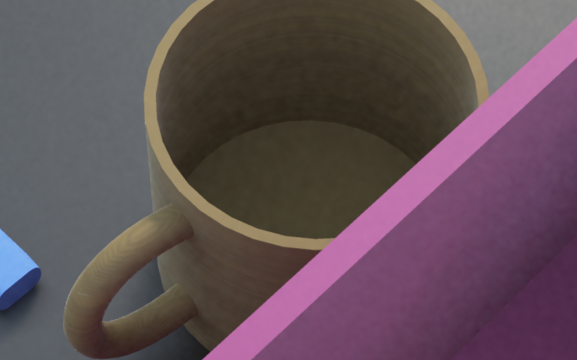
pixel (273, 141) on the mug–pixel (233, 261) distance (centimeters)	9
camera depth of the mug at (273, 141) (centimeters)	54
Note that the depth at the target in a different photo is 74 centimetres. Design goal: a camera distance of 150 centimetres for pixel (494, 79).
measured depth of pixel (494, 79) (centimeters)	55
